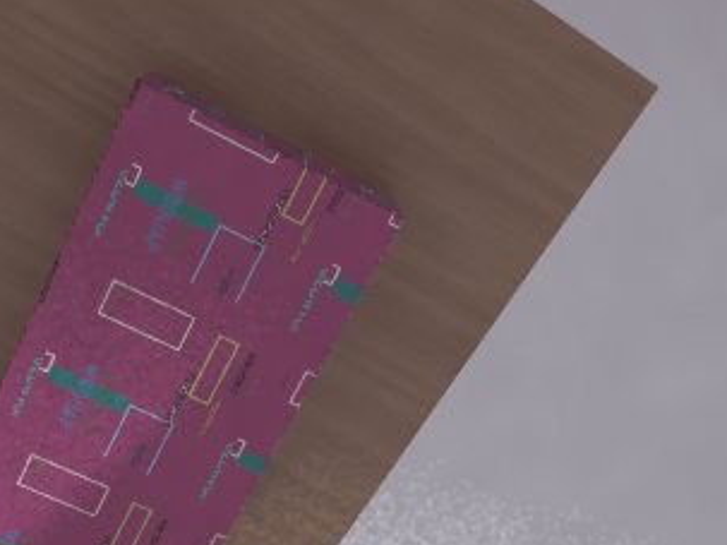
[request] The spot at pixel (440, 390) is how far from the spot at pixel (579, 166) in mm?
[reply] 101
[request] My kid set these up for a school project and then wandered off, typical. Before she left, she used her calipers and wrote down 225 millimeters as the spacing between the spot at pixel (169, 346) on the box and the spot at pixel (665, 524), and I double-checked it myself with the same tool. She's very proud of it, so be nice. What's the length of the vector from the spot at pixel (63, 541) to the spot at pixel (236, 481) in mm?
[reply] 69
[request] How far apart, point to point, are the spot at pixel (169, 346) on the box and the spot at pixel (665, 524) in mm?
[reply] 225
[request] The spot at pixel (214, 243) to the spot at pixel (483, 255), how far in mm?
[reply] 105
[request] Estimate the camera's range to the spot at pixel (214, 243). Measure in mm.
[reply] 311
